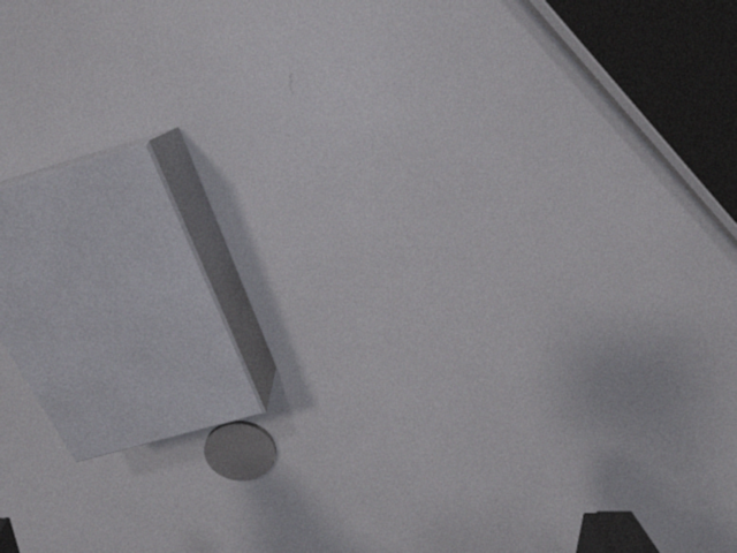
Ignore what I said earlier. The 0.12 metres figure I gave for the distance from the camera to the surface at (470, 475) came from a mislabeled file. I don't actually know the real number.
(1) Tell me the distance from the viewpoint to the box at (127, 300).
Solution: around 0.13 metres
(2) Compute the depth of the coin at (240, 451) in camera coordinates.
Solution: around 0.18 metres
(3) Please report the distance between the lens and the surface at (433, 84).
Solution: around 0.14 metres
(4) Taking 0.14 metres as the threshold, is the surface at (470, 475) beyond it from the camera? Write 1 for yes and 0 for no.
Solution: 1
